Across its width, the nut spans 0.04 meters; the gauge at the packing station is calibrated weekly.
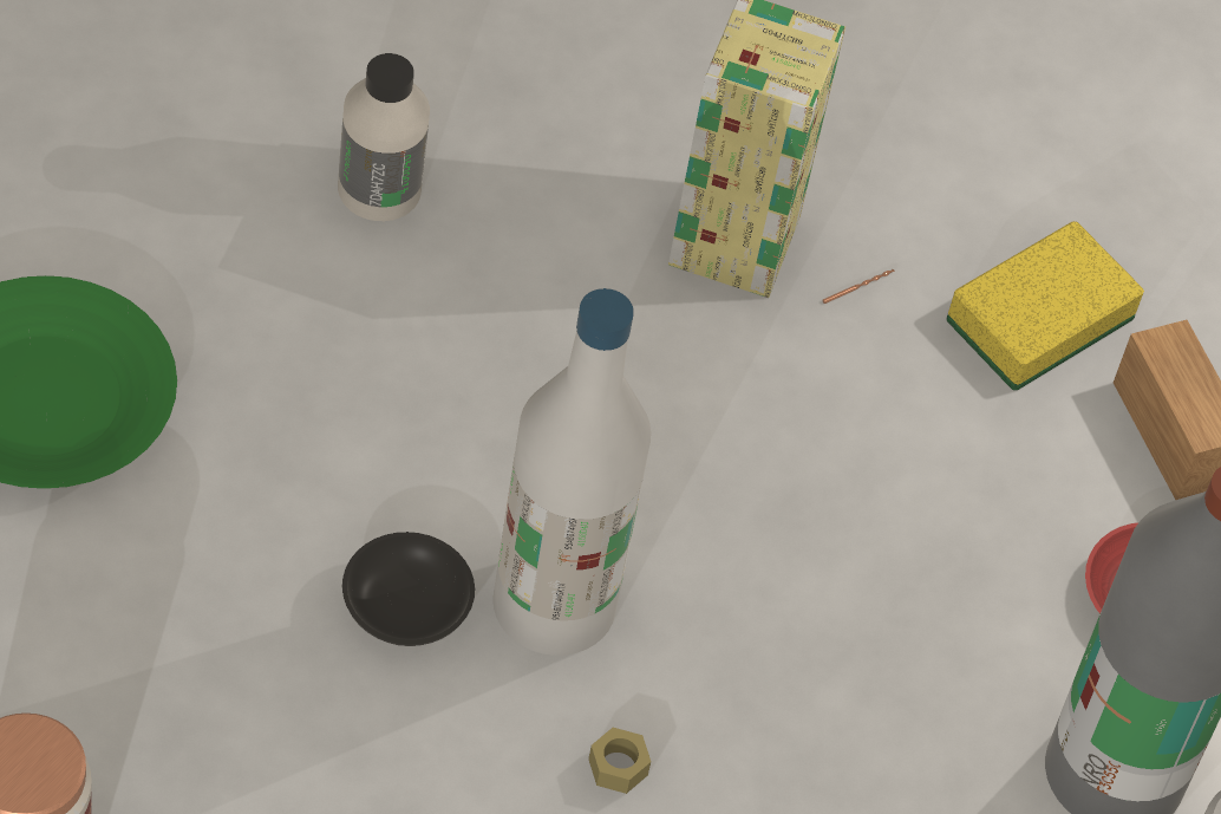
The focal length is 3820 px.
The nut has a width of 0.04 meters.
